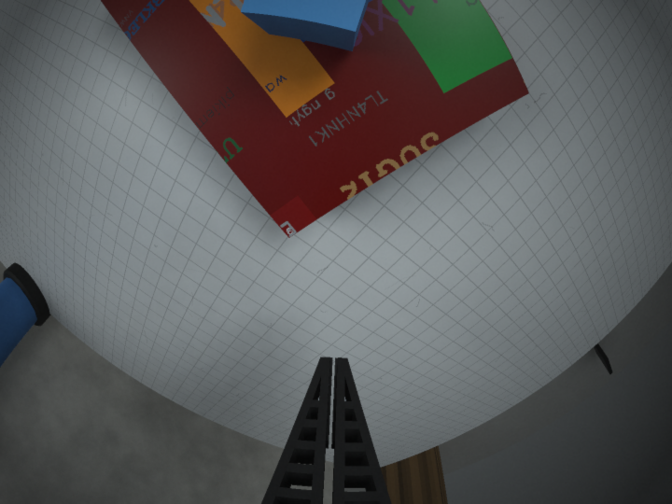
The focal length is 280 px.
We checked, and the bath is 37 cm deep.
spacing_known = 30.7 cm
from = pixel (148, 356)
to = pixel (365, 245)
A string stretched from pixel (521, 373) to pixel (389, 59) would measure 37.4 cm.
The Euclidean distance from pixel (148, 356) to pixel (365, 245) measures 30.7 cm.
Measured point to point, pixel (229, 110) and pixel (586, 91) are 24.6 cm apart.
